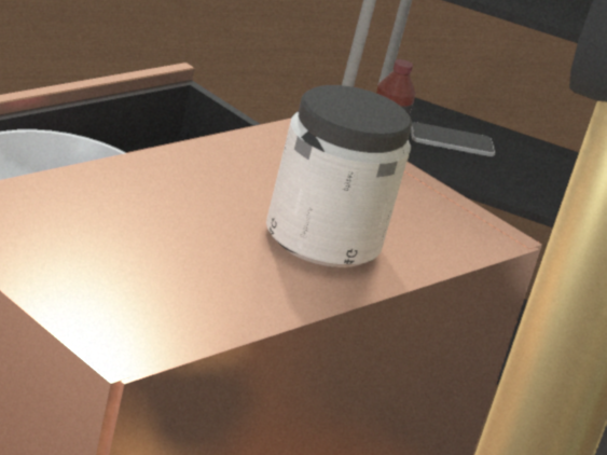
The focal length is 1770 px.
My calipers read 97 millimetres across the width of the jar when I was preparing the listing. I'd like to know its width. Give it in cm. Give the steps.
Actual size = 9.7 cm (from the question)
No estimate is needed, so the answer is 9.7 cm.
